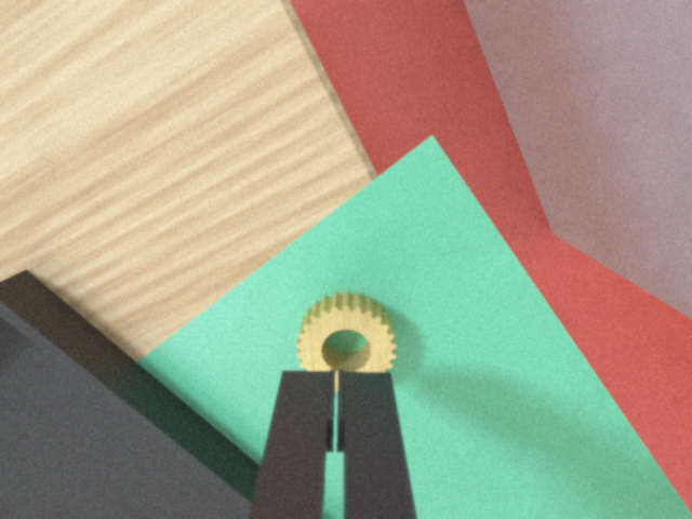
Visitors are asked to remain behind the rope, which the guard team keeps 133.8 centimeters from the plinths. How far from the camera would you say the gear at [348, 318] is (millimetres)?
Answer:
130 mm
